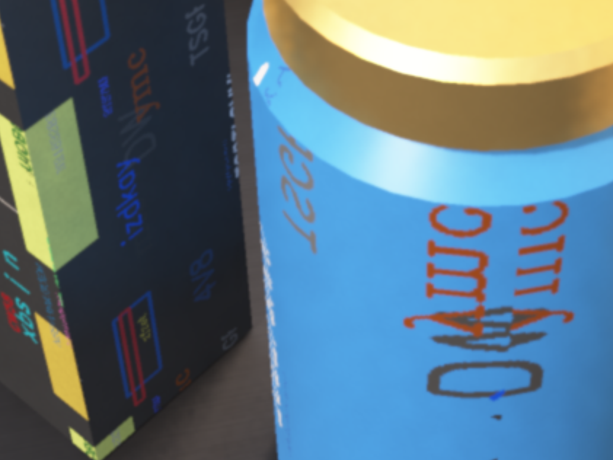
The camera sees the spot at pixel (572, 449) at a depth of 25 centimeters.
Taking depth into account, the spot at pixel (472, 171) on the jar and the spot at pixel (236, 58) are 16.9 centimeters apart.
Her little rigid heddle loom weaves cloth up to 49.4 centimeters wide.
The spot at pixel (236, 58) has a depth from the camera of 36.6 centimeters.
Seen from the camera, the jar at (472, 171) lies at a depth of 20.3 centimeters.
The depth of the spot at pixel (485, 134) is 19.7 centimeters.
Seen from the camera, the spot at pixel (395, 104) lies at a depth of 19.7 centimeters.
